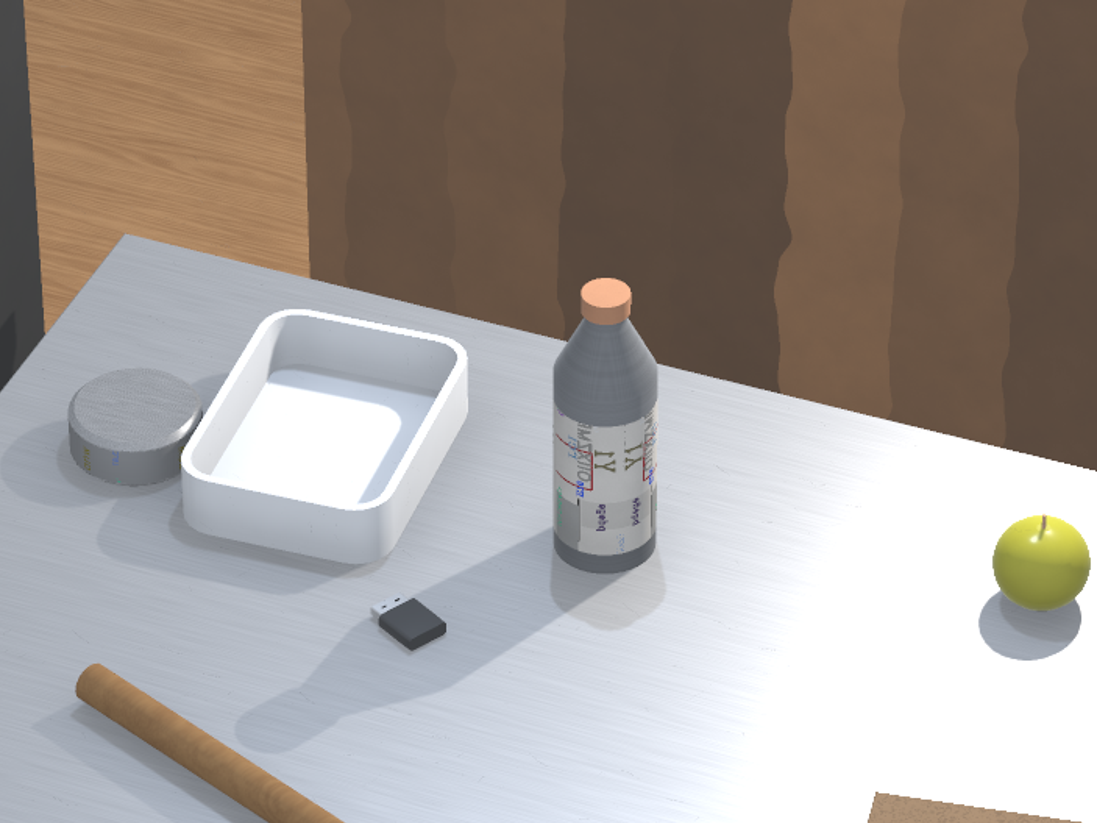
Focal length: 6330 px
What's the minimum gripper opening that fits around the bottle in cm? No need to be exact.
roughly 6 cm
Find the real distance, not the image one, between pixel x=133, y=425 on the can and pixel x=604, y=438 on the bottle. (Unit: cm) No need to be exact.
roughly 32 cm
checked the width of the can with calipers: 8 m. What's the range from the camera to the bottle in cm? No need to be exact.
roughly 384 cm
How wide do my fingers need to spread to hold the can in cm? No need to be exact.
It looks closer to 8 cm, so I'd double-check that 8 m.
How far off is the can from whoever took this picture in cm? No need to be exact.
roughly 398 cm
